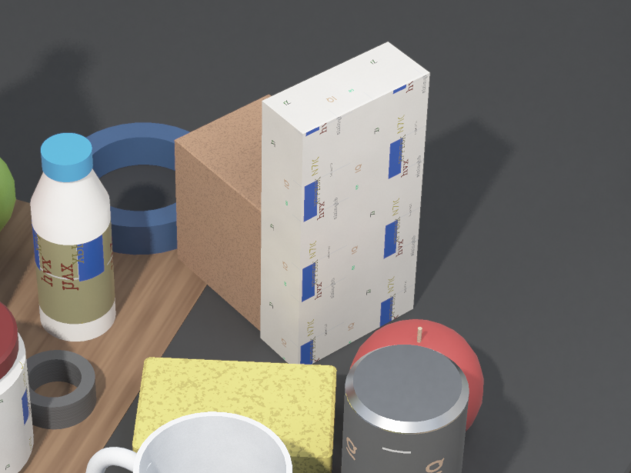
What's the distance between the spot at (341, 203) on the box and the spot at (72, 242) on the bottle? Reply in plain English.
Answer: Going straight from the spot at (341, 203) on the box to the spot at (72, 242) on the bottle covers 163 millimetres.
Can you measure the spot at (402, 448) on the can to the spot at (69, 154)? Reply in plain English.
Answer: The straight-line distance between the spot at (402, 448) on the can and the spot at (69, 154) is 280 millimetres.
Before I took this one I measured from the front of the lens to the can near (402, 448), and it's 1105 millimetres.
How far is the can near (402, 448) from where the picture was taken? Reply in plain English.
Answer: The camera is separated from the can near (402, 448) by 1105 millimetres.
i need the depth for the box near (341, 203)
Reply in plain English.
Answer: The camera depth at the box near (341, 203) is 1223 millimetres.
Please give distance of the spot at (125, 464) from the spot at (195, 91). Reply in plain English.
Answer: The distance from the spot at (125, 464) to the spot at (195, 91) is 424 millimetres.
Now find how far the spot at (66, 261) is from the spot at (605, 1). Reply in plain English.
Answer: A string stretched from the spot at (605, 1) to the spot at (66, 261) would measure 506 millimetres.
